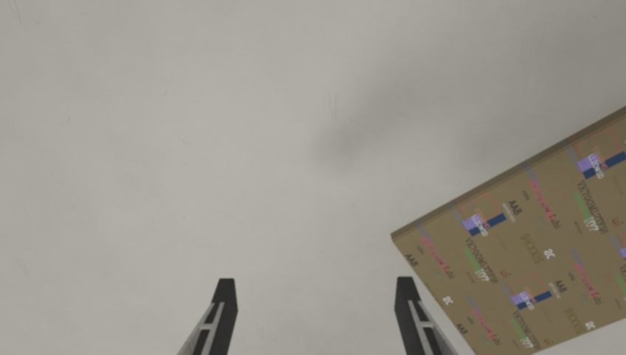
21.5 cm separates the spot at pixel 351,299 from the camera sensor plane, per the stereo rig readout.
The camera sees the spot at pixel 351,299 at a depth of 21.5 cm.
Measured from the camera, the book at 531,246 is 18.5 cm away.
